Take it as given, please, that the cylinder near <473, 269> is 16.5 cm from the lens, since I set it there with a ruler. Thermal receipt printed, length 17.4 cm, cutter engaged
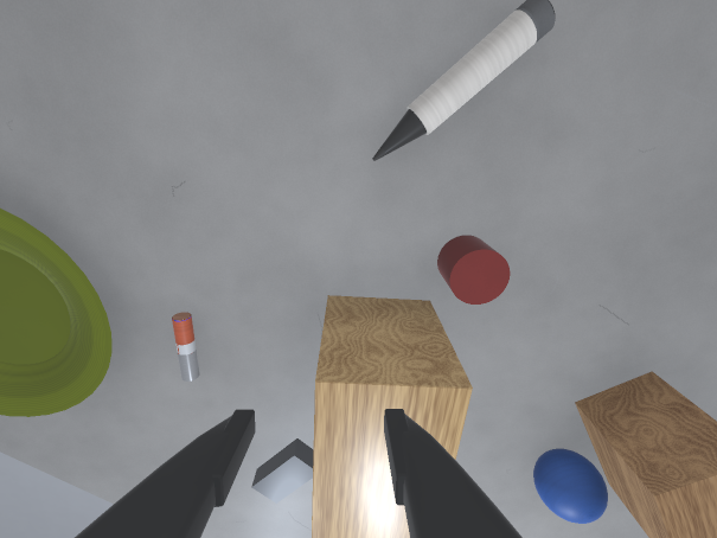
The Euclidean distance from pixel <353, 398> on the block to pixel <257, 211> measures 10.9 cm.
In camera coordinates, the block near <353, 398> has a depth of 13 cm.
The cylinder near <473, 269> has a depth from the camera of 16.5 cm.
